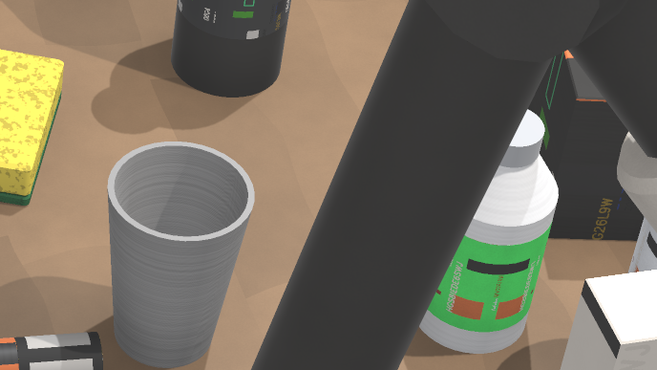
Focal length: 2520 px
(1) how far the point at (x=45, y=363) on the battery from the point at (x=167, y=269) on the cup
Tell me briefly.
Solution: Looks like 73 mm.
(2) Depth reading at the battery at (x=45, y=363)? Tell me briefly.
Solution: About 1154 mm.
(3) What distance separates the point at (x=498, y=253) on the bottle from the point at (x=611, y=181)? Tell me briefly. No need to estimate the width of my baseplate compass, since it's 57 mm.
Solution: Roughly 115 mm in a straight line.
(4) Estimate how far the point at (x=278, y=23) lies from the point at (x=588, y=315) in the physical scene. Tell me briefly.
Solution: Approximately 363 mm.
